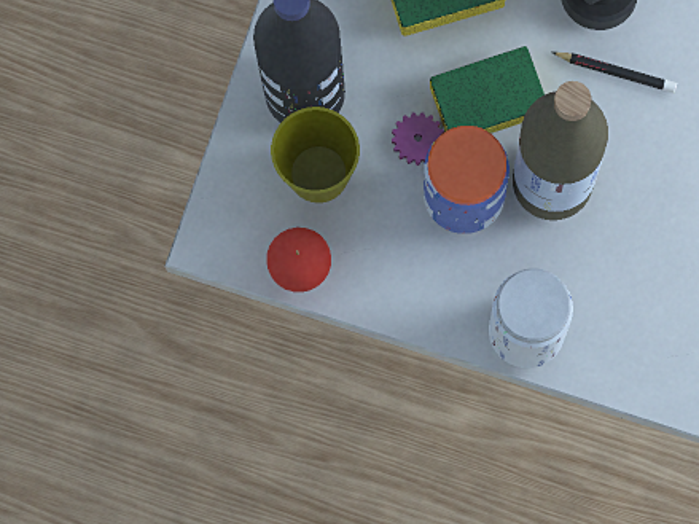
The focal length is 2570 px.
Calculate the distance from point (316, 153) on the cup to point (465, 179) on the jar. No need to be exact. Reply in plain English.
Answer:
approx 0.2 metres
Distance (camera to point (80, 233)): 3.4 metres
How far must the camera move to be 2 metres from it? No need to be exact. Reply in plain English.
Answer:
That would be 1.4 metres.
